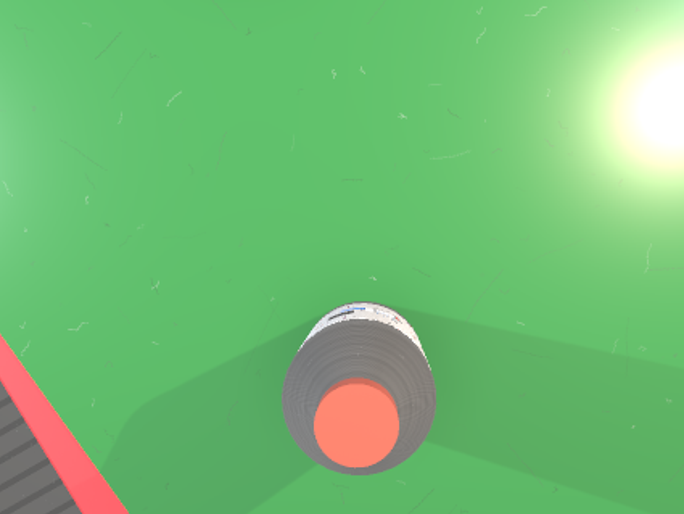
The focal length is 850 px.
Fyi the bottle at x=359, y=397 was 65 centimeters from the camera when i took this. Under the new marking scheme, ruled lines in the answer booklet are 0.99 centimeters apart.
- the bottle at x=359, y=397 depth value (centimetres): 65
